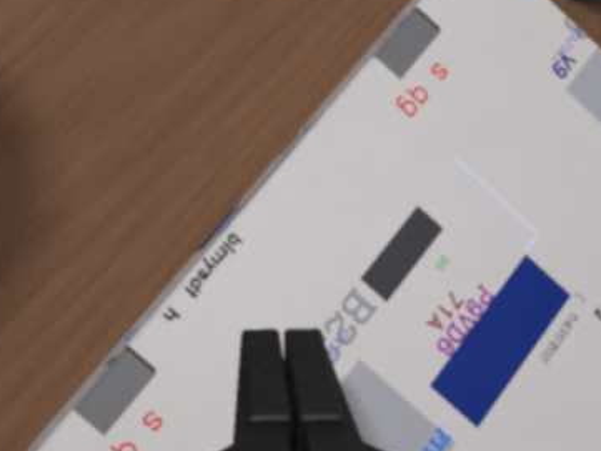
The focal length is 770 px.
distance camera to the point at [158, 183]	0.19 m
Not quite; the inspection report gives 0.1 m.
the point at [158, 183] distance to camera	0.1 m
